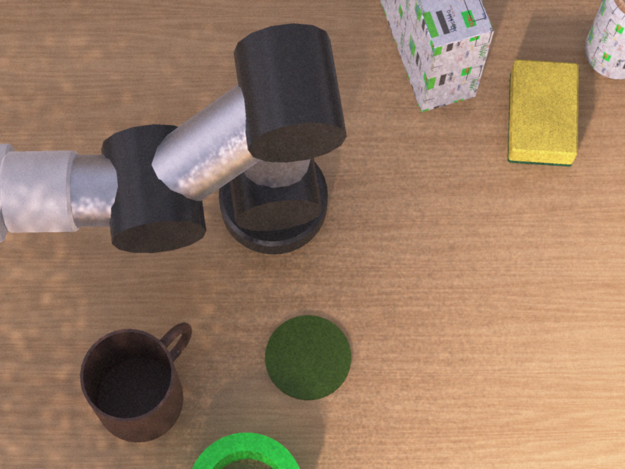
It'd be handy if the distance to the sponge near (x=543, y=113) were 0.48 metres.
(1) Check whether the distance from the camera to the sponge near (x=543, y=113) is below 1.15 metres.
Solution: nope
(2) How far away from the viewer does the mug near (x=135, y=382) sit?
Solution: 1.45 metres
